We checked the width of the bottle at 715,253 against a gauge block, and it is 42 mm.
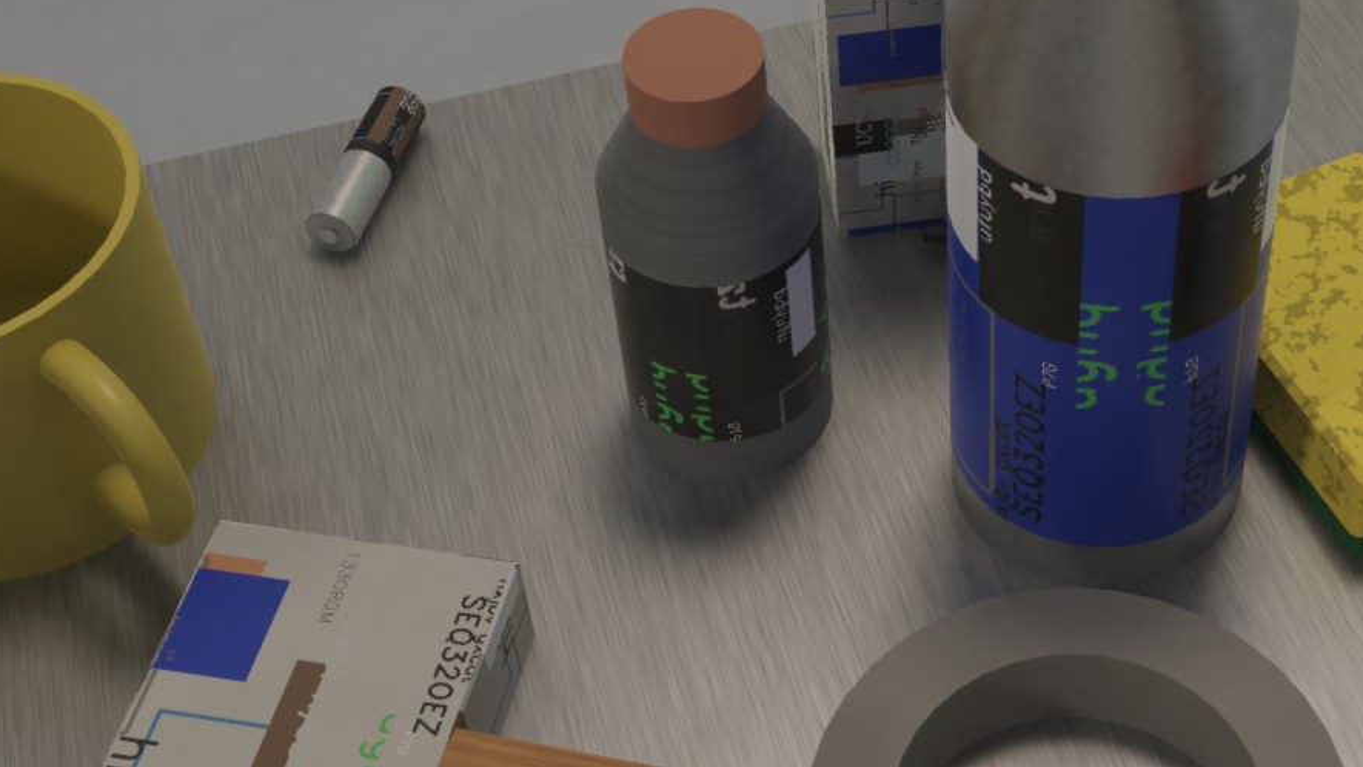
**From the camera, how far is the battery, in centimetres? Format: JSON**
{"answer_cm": 55.9}

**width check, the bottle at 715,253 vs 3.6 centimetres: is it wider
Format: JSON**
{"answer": true}

